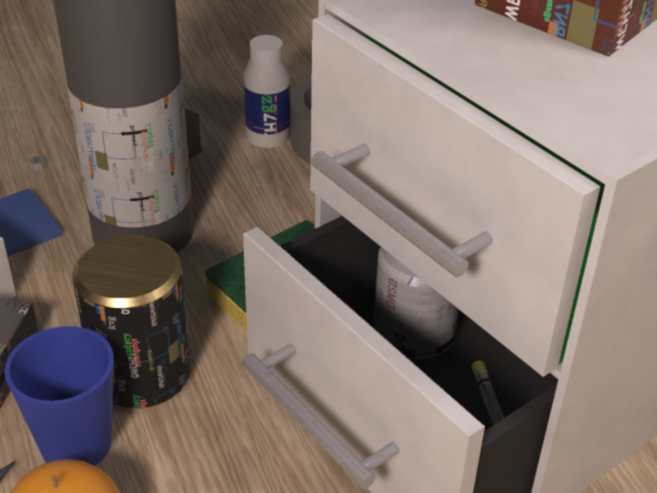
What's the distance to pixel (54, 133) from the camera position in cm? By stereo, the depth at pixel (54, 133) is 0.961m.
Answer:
96.1 centimeters
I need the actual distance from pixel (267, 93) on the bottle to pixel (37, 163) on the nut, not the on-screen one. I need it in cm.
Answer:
20.8 centimeters
